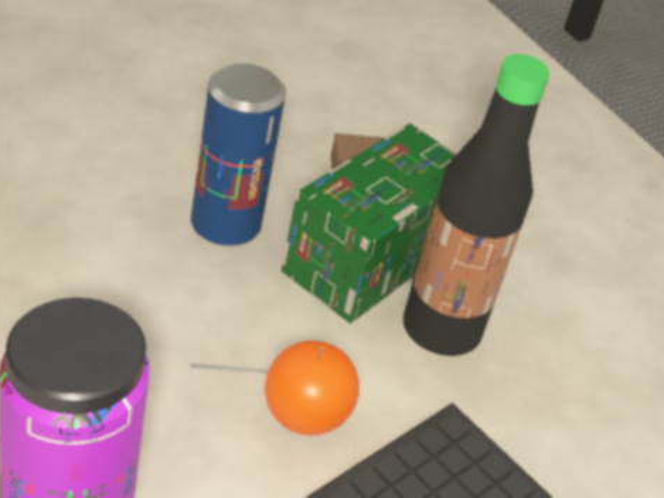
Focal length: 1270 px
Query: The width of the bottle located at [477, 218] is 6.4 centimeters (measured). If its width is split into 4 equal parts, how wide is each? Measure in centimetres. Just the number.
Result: 1.6
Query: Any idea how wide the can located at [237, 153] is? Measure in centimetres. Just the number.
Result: 5.7
